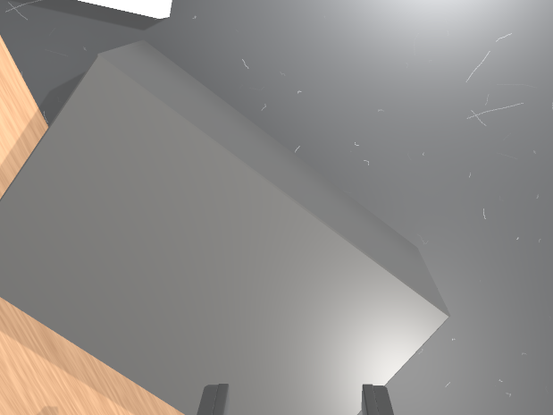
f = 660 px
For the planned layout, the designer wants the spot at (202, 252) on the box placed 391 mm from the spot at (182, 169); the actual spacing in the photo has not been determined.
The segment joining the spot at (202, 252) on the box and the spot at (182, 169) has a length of 42 mm.
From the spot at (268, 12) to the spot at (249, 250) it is 143 mm.
